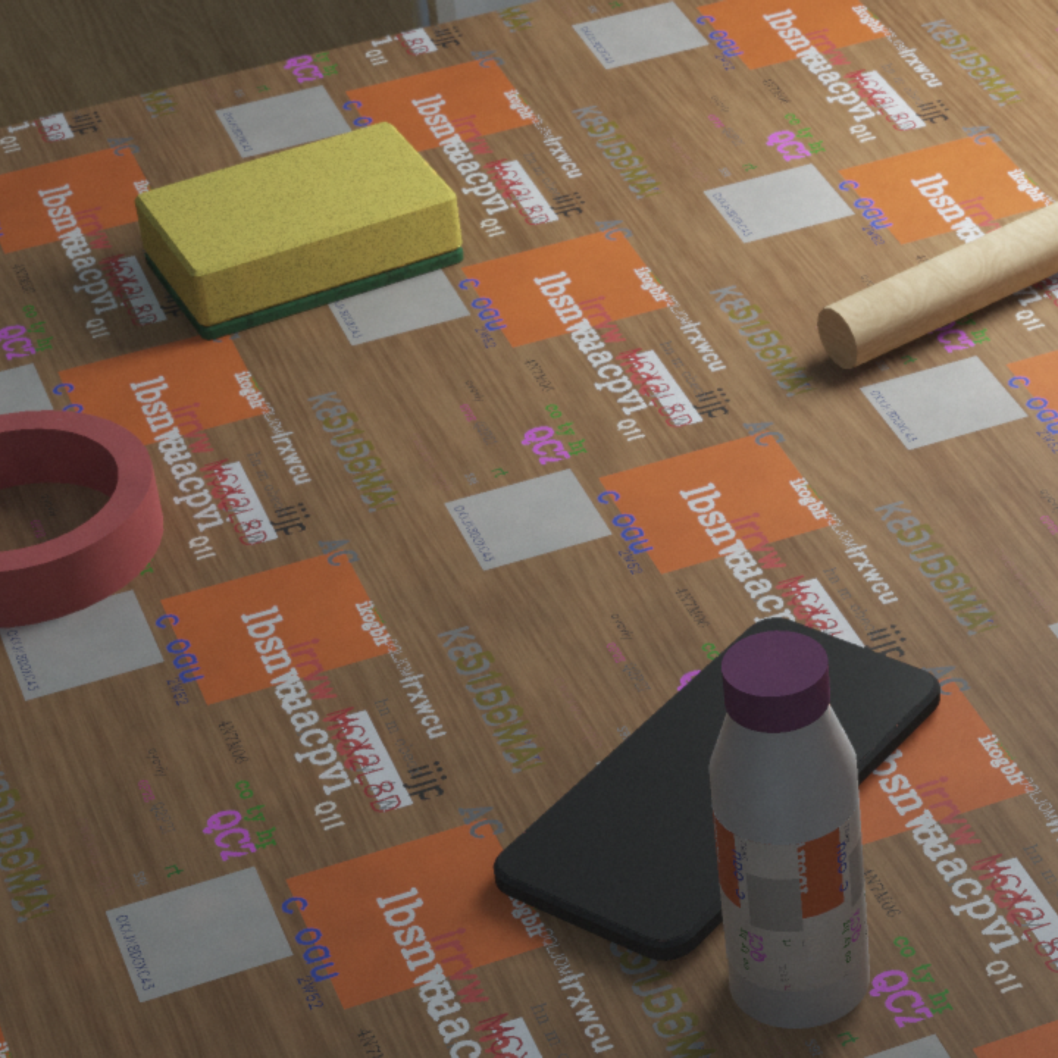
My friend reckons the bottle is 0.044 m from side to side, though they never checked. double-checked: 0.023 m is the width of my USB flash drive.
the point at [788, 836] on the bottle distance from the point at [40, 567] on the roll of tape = 0.345 m
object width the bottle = 0.042 m
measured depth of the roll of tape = 1.215 m
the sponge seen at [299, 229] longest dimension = 0.12 m
